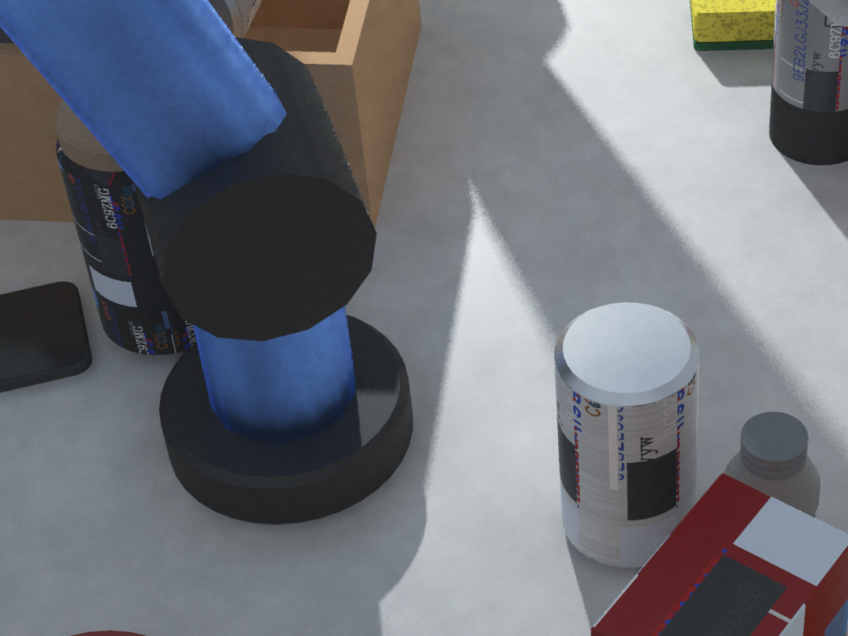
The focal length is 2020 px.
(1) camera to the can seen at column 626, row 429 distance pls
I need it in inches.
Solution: roughly 35.5 inches
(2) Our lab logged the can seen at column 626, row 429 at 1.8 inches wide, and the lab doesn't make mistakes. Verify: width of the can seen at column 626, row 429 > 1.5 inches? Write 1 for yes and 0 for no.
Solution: 1
